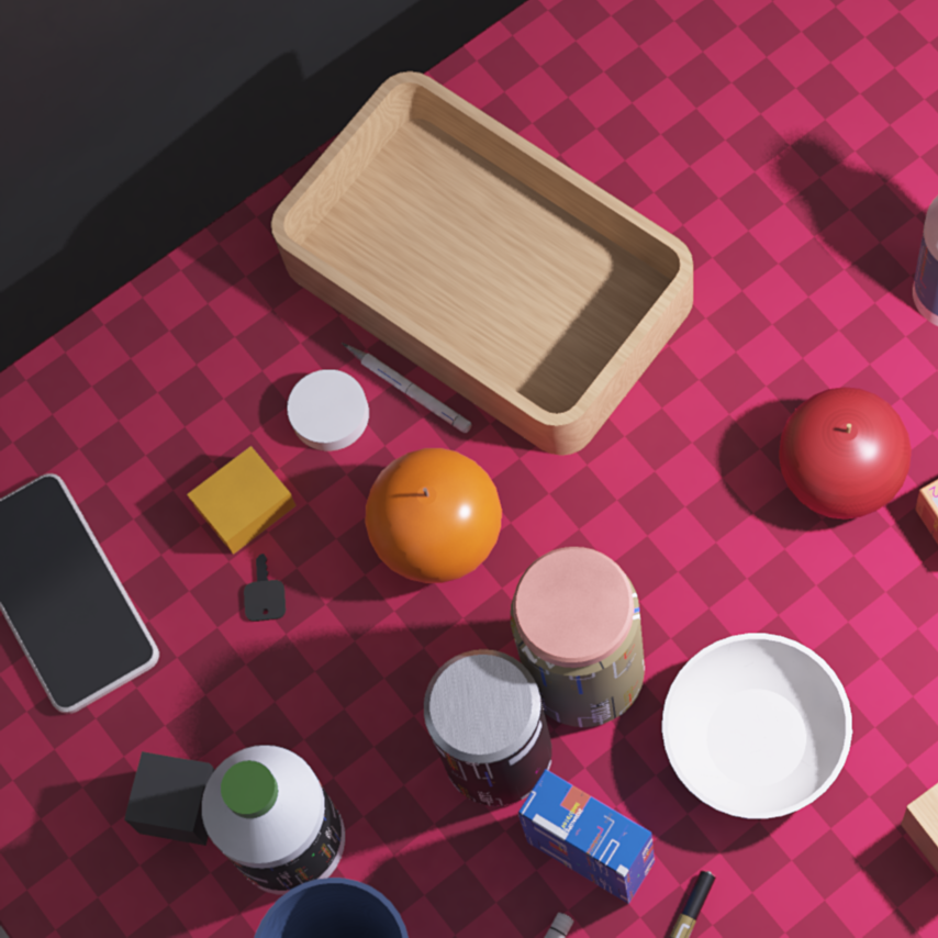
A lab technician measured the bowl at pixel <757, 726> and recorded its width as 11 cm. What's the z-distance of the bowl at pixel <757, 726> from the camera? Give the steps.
Real size ~ 11.0 cm, as given
Endpoints: (663, 726), (850, 726)
Apparent size = 850 - 663 = 187 px
Focal length ~ 2490 px
Distance from the camera = focal length * real size / apparent size = 2490 * 11.0 / 187 = 146.5 cm
